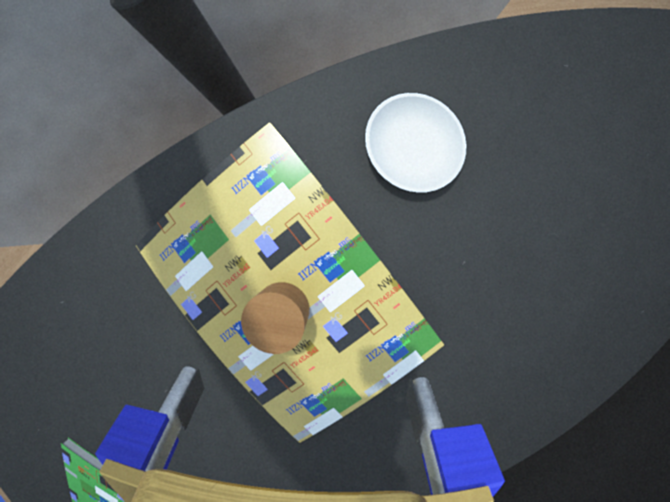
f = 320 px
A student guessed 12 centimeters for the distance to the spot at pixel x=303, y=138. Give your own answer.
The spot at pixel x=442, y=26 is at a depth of 84.5 centimeters.
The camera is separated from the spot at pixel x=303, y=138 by 27.3 centimeters.
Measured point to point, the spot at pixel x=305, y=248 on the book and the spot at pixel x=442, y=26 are 103 centimeters apart.
